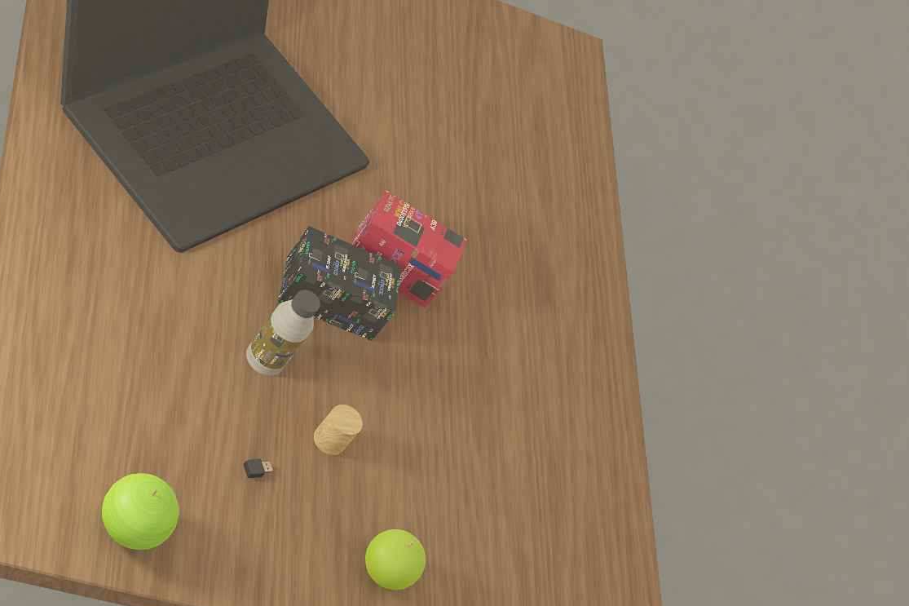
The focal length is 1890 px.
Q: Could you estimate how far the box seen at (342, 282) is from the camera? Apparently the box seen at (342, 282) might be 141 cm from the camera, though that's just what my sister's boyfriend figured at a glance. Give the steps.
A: Real size ~ 14.2 cm
Endpoints: (286, 261), (394, 306)
Apparent size = sqrt((394 - 286)**2 + (306 - 261)**2) = 117 px
Distance = focal length * real size / apparent size = 1890 * 14.2 / 117 = 229.4 cm
